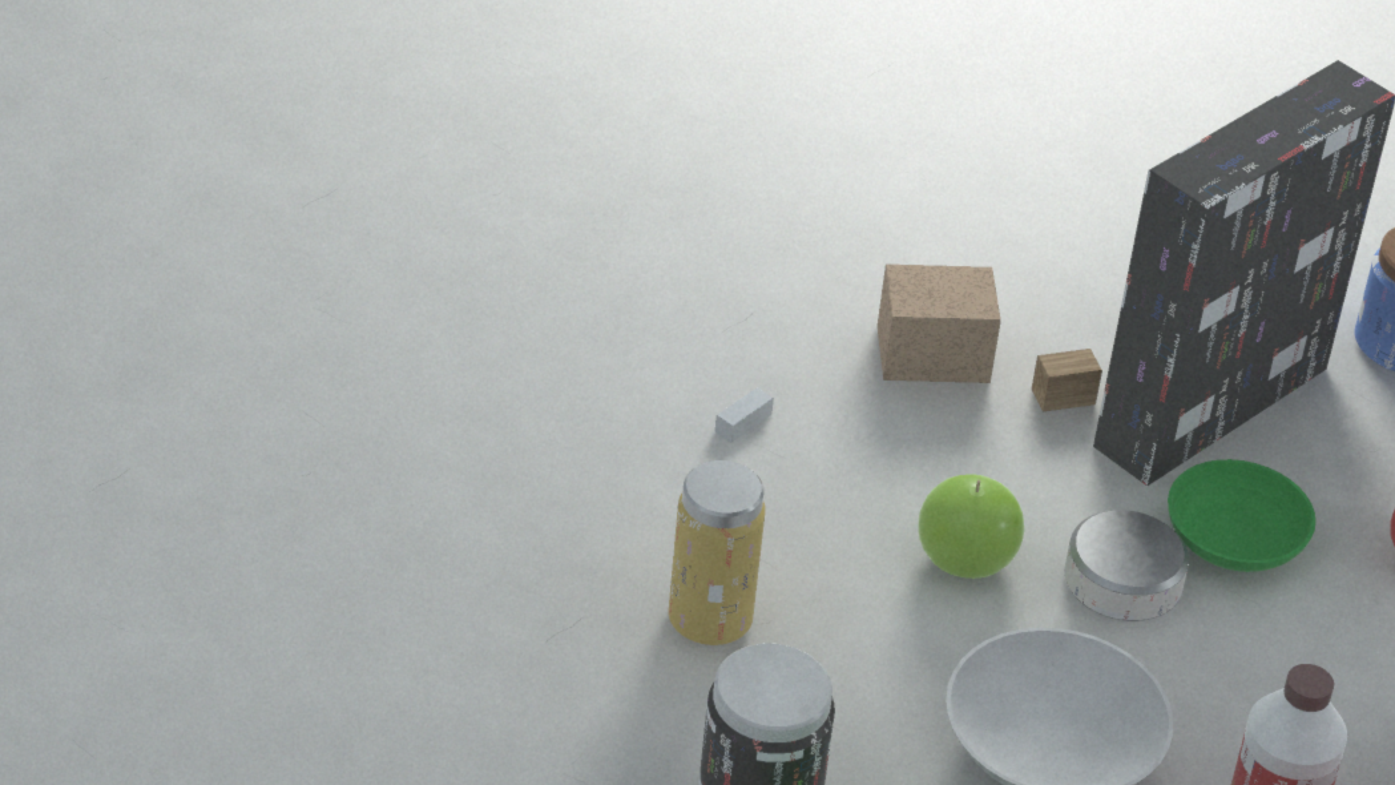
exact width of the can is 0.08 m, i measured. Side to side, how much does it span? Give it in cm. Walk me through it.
Physical size = 8.0 cm (your figure)
Answer: 8.0 cm
